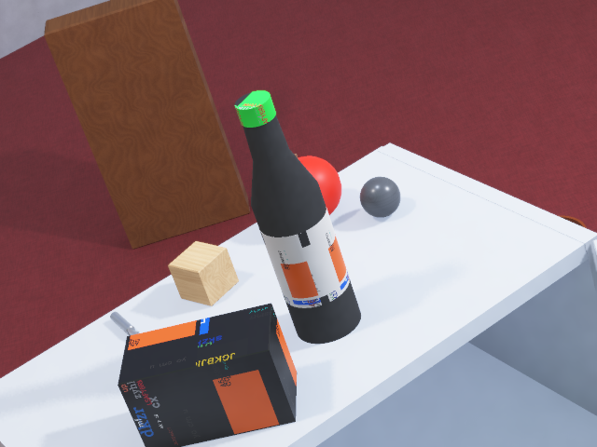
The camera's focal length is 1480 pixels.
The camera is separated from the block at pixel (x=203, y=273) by 138 cm.
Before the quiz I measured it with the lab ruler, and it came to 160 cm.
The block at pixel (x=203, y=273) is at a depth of 160 cm.
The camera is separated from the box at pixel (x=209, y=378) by 138.1 cm.
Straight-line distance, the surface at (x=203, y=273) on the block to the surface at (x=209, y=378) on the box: 23.8 cm.
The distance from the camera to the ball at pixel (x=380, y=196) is 164.2 cm.
